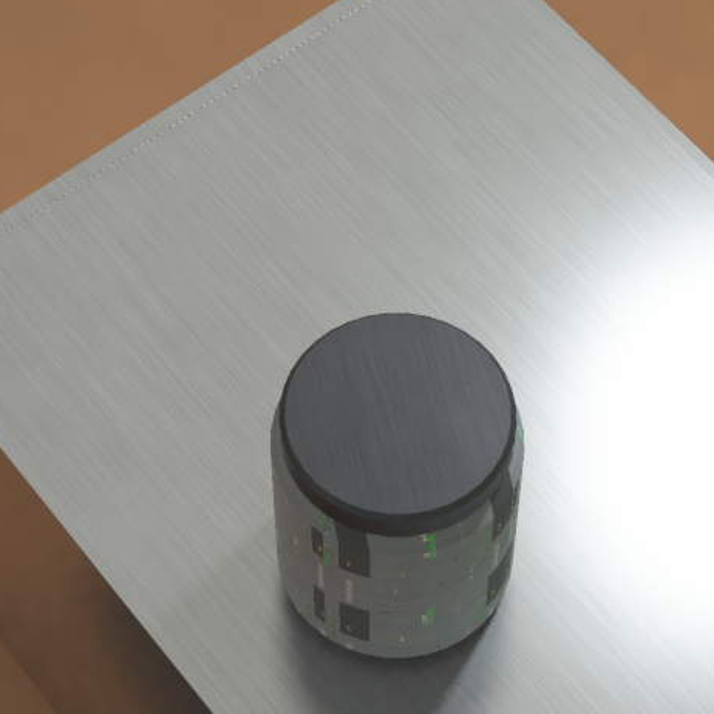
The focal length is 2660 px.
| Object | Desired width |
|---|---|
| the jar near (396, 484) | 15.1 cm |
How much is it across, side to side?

Measured across, the jar near (396, 484) comes to 8.4 cm.

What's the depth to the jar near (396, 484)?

The jar near (396, 484) has a depth from the camera of 88 cm.

